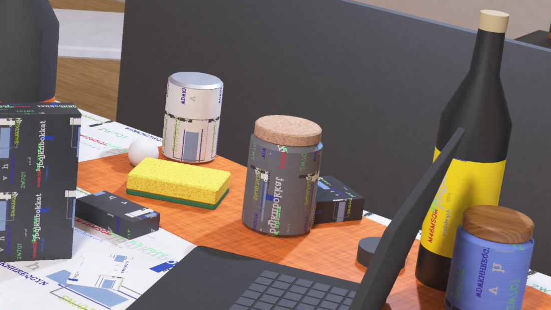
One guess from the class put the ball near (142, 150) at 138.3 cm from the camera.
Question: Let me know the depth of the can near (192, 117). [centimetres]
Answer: 158

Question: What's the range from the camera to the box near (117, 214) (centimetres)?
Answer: 135

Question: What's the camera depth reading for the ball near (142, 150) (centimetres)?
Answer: 154.5

